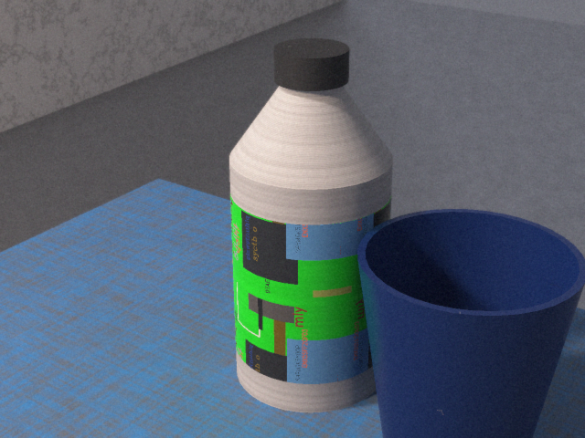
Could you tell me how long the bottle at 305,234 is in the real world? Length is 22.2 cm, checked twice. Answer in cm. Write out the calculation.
True span ≈ 22.2 cm (given)
Answer: 22.2 cm
